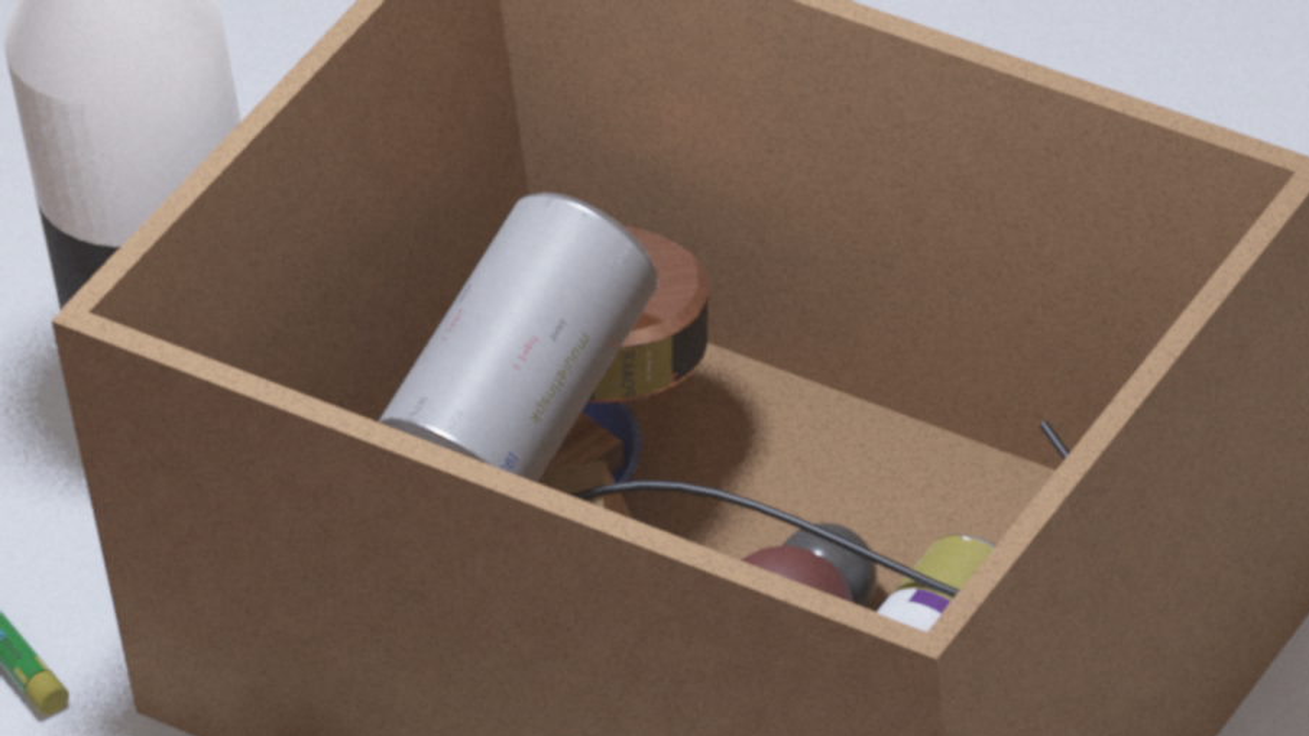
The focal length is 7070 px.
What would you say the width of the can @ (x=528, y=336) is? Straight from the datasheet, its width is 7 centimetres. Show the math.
Actual span = 7.0 cm (from the question)
Answer: 7.0 cm
